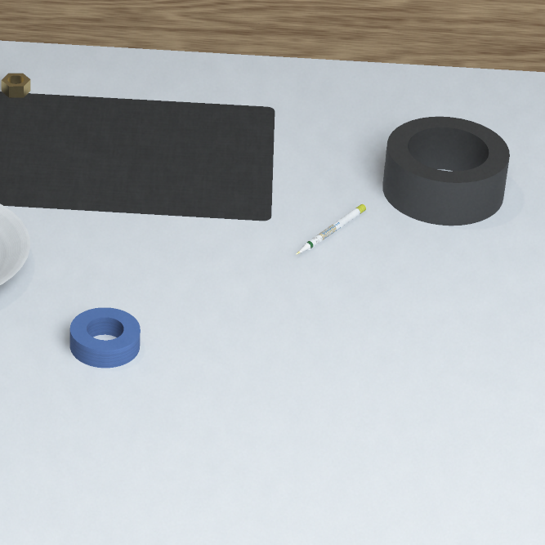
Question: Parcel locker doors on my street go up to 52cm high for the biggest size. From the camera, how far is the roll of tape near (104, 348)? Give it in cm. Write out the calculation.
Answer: Physical size ≈ 5.9 cm
Edge pixels: (70, 337), (140, 337)
Size in pixels = 140 − 70 = 70 px
Focal length ≈ 2200 px
Depth = focal length × physical size / size in pixels = 2200 × 5.9 / 70 = 185.4 cm
